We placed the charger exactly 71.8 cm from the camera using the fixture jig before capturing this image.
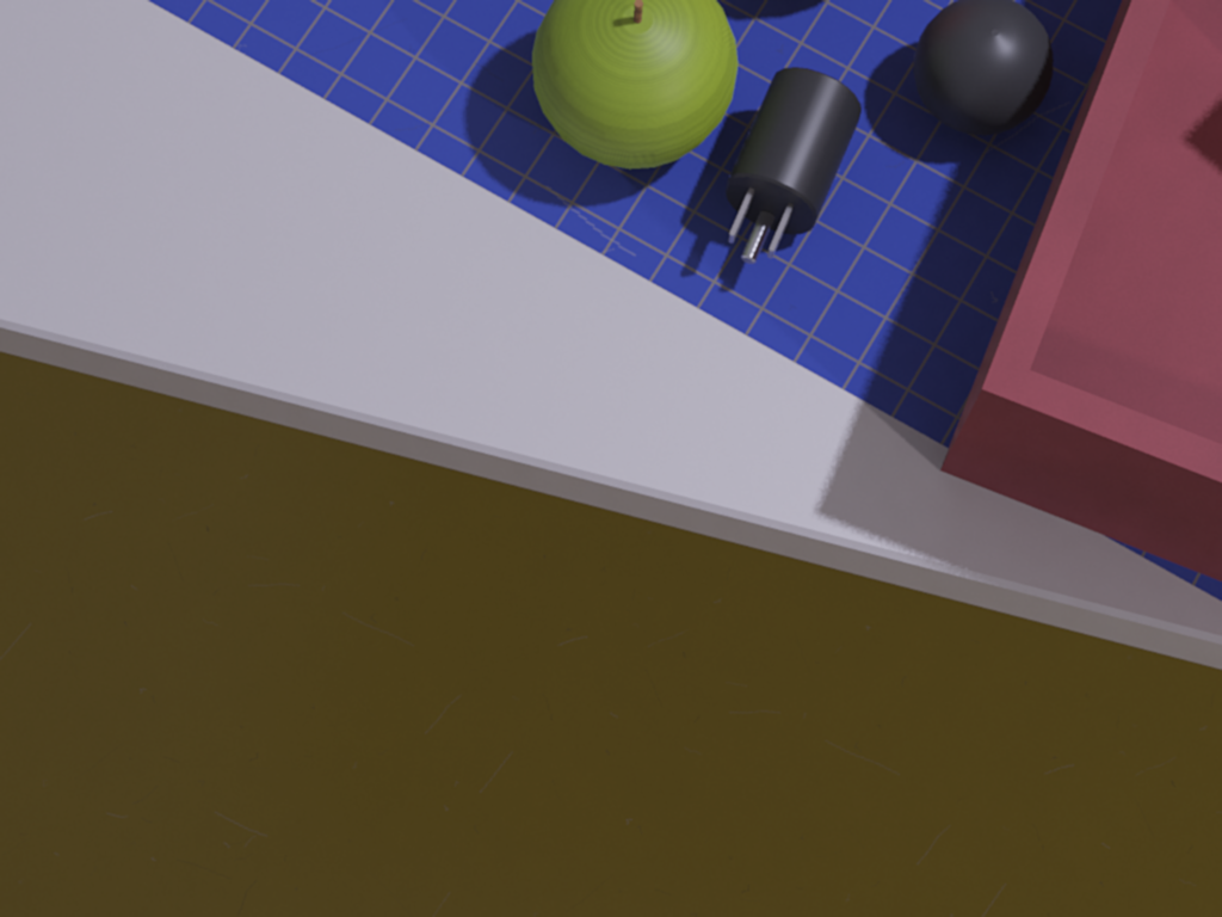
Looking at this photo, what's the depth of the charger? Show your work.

Depth ≈ 71.8 cm (given)
No estimate is needed, so the answer is 71.8 cm.
